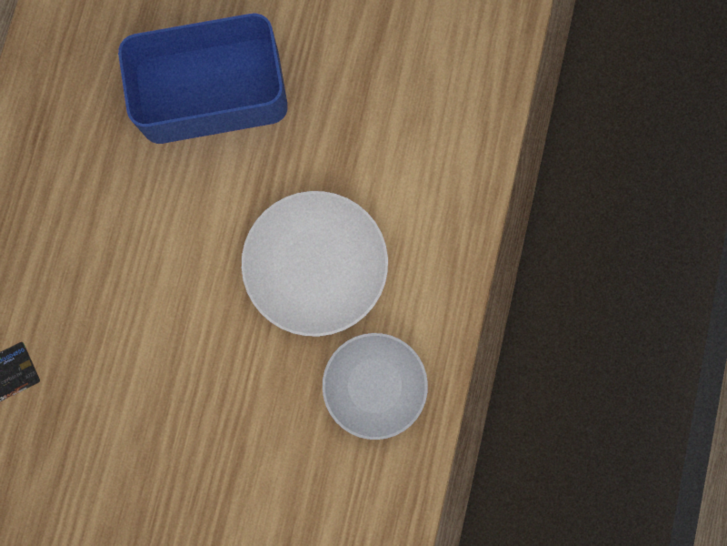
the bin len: 19.1cm
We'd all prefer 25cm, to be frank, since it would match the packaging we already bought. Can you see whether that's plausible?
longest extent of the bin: 19.1cm
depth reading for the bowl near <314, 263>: 97.3cm
